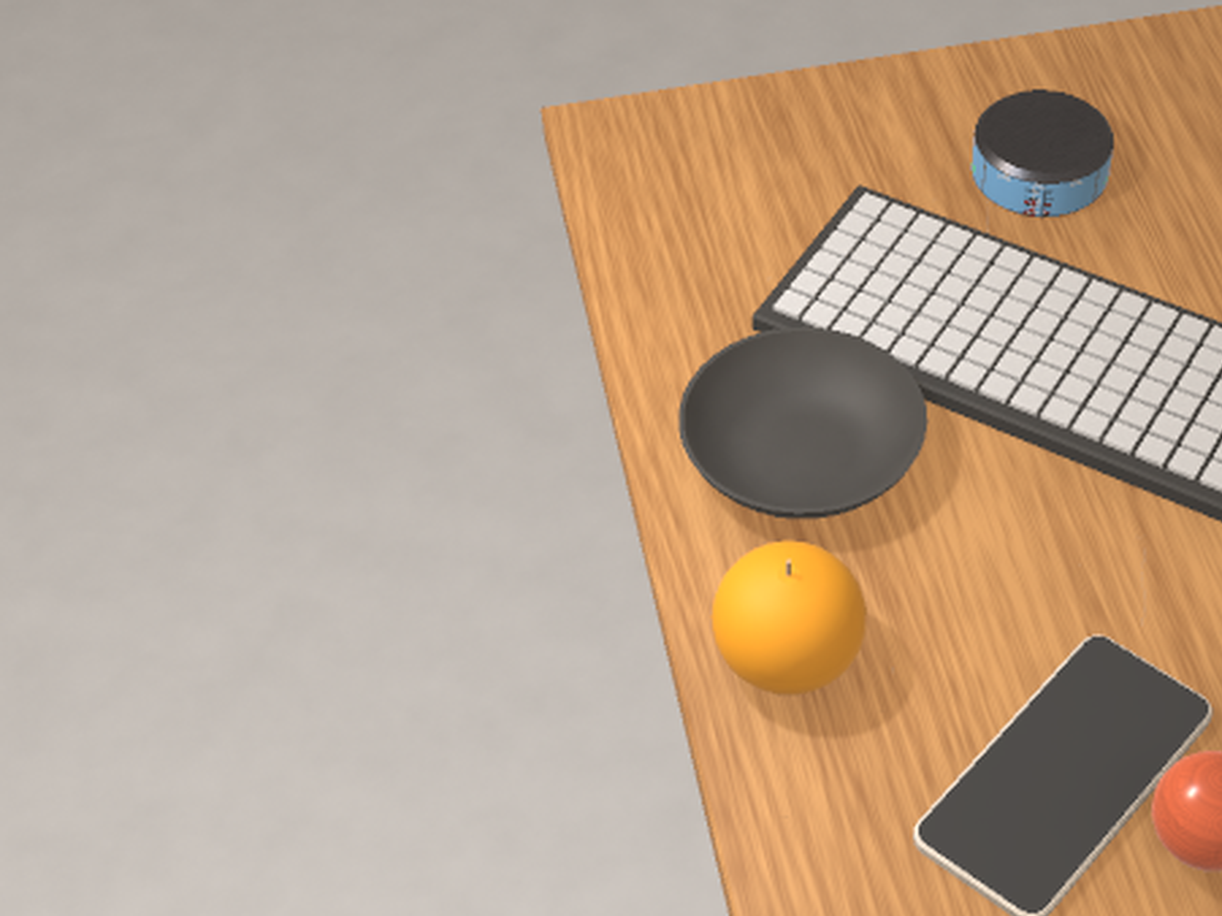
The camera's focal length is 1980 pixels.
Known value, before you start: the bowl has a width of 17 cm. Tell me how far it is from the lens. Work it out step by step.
Physical span: about 17.0 cm, as given
Edge pixels: (678, 424), (925, 424)
Span in the image = 925 - 678 = 247 px
Depth = focal length * physical span / span in the image = 1980 * 17.0 / 247 = 136.3 cm
